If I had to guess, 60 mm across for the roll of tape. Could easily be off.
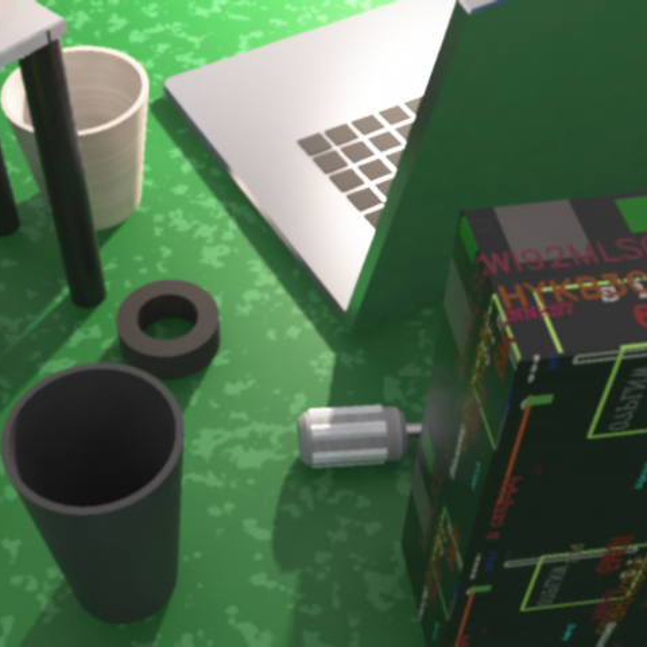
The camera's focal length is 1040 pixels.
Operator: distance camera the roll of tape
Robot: It's 554 mm away.
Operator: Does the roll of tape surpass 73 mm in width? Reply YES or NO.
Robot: NO
